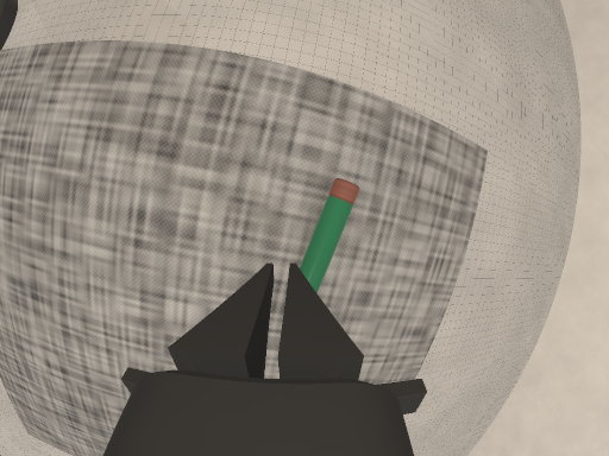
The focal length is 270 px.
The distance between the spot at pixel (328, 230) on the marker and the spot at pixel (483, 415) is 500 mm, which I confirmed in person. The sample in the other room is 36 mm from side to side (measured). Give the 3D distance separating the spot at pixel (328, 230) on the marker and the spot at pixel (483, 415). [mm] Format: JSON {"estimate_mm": 500}
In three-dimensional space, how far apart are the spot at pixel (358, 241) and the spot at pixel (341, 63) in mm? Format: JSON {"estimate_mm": 141}
